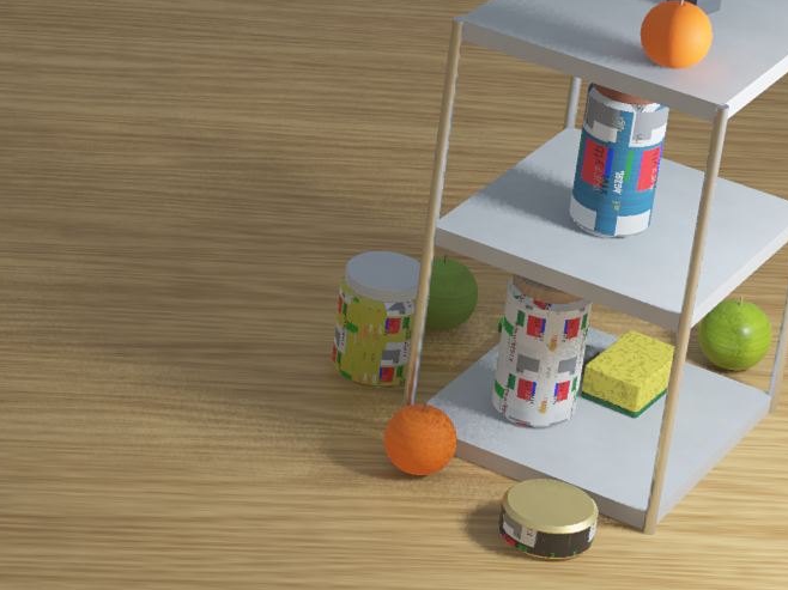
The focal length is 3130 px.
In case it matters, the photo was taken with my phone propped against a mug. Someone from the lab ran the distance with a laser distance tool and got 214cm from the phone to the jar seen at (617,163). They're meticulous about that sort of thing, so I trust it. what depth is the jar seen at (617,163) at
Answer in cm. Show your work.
Distance from the camera ≈ 214.0 cm (your figure)
Answer: 214.0 cm
